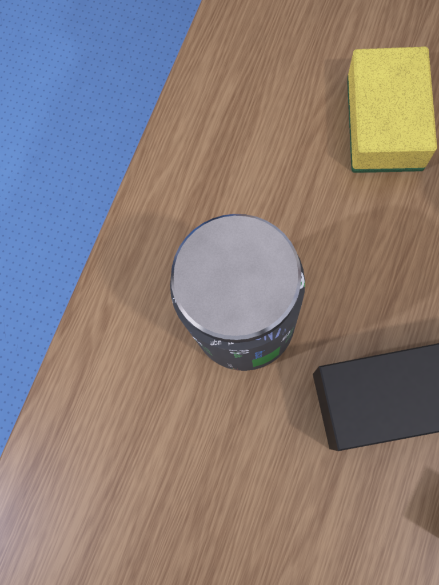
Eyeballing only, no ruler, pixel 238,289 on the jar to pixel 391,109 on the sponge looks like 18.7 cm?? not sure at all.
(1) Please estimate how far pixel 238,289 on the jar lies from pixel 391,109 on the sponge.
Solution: 23.3 cm.
